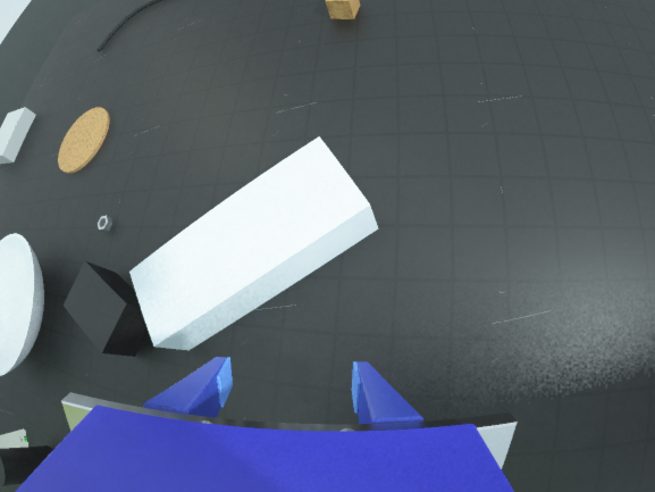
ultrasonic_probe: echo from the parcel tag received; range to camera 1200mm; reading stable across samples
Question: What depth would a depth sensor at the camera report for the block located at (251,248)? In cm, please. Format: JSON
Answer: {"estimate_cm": 20.6}

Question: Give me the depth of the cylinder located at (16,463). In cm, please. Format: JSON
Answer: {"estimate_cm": 19.5}

